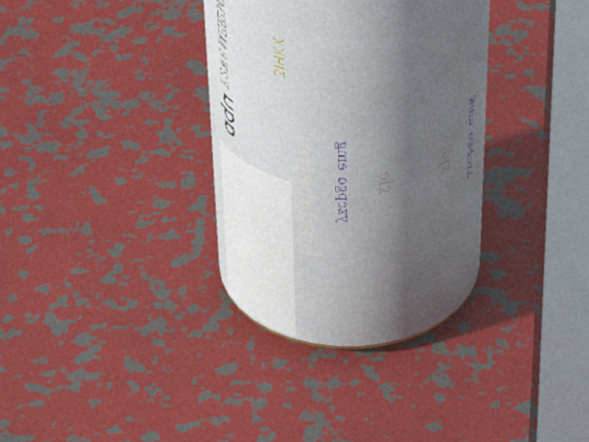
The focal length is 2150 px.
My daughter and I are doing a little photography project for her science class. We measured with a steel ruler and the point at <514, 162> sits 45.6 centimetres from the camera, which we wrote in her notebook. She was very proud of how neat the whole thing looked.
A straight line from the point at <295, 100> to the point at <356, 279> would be 4.1 centimetres long.
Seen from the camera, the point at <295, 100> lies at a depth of 37.3 centimetres.
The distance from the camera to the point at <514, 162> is 45.6 centimetres.
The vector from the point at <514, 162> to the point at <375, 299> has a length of 7 centimetres.
